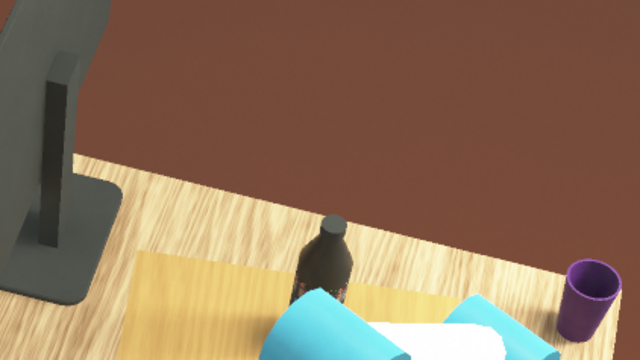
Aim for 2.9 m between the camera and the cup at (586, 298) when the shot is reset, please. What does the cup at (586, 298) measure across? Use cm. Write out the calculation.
Distance from the camera ≈ 227.0 cm
Edges: (562, 290), (606, 311)
Apparent size = √((606 - 562)² + (311 - 290)²) = 49 px
Focal length ≈ 1880 px
Actual size = distance from the camera · apparent size / focal length = 227.0 · 49 / 1880 = 5.9 cm
